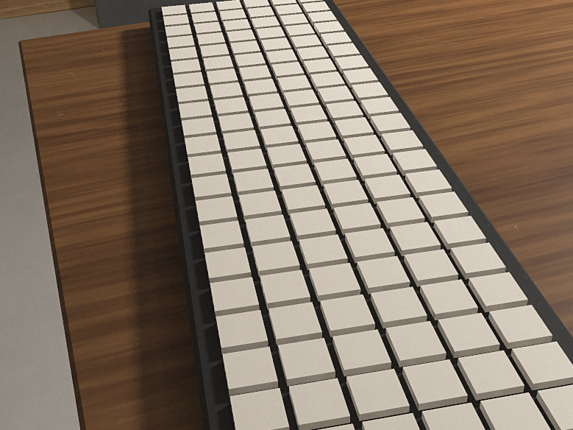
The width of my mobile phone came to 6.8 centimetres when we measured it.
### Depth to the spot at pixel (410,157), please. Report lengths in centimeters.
37.2 centimetres

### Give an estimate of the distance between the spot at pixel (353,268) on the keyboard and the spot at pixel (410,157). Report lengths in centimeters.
8.4 centimetres

